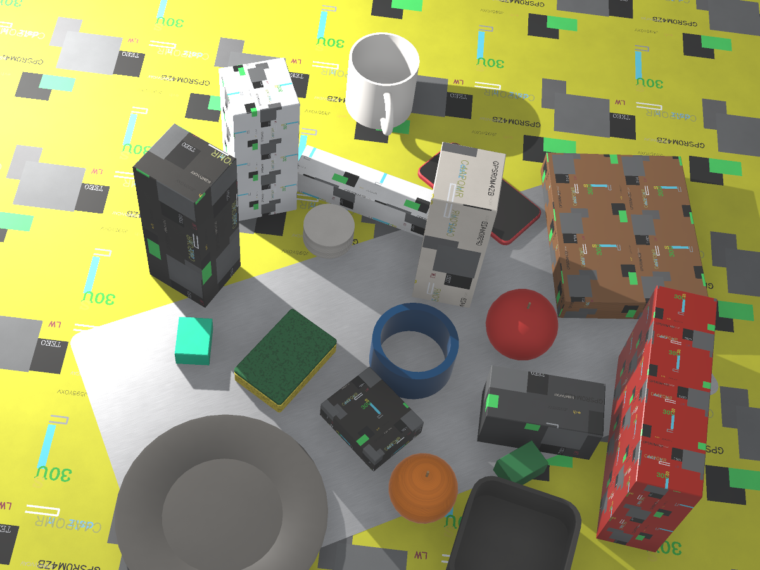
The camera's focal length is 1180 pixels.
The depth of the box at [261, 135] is 1.27 m.
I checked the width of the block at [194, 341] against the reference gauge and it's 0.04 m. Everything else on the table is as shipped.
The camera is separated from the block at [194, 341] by 1.34 m.
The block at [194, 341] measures 0.04 m across.
